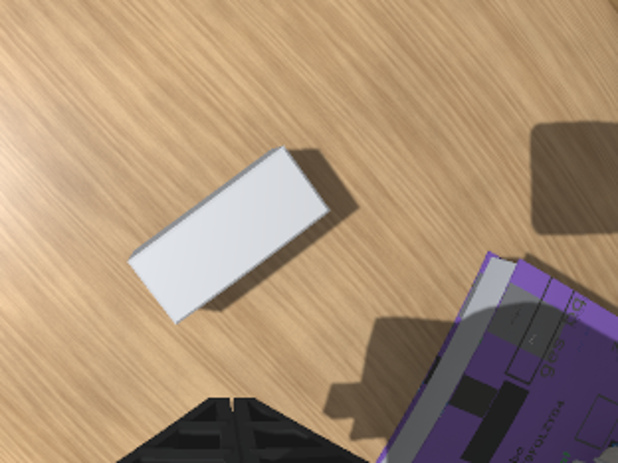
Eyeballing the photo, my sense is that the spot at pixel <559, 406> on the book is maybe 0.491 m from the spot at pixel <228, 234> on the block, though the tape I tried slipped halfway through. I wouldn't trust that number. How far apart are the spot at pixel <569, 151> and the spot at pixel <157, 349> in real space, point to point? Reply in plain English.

Between the spot at pixel <569, 151> and the spot at pixel <157, 349>, the distance is 0.177 m.

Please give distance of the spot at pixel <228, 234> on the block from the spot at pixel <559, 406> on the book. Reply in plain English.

The segment joining the spot at pixel <228, 234> on the block and the spot at pixel <559, 406> on the book has a length of 0.144 m.

